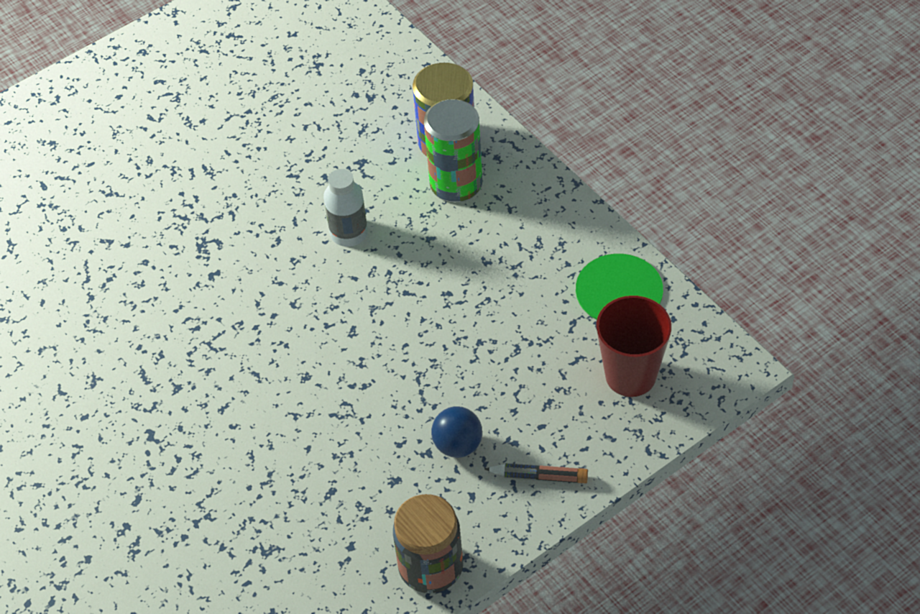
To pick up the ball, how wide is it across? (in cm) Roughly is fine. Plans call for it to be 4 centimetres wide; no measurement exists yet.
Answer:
5 centimetres
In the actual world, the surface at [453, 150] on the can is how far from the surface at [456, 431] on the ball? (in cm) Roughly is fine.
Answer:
37 centimetres
